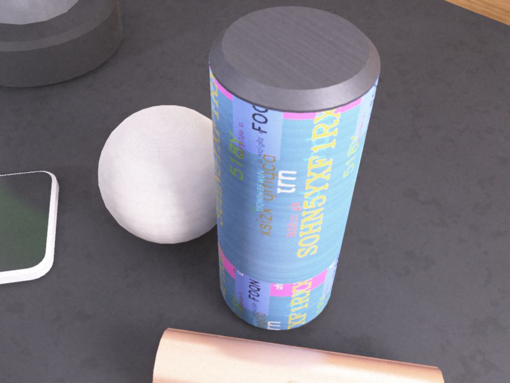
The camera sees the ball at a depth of 238 millimeters.
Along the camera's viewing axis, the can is 169 millimeters out.
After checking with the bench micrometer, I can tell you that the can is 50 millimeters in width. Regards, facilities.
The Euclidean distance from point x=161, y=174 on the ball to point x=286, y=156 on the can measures 85 millimeters.
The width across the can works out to 50 millimeters.
